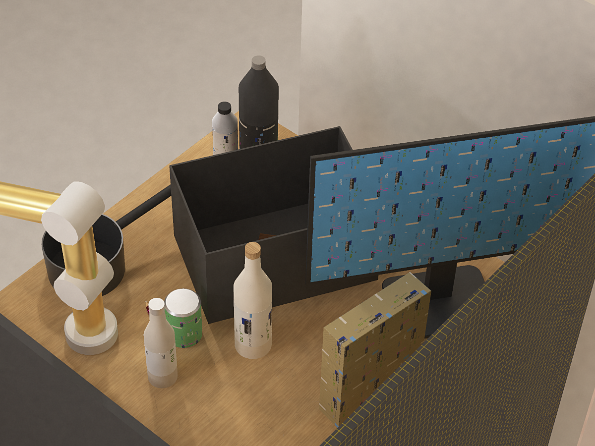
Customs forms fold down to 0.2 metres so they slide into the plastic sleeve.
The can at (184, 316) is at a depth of 2.75 metres.
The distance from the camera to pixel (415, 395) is 2.31 metres.
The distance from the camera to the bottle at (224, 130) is 3.12 metres.
